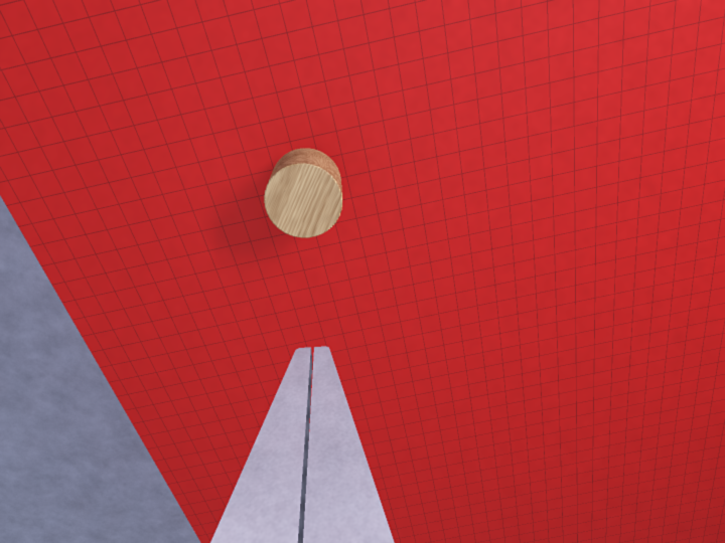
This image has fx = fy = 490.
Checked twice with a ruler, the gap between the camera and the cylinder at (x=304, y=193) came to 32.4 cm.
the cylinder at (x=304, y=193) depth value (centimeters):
32.4
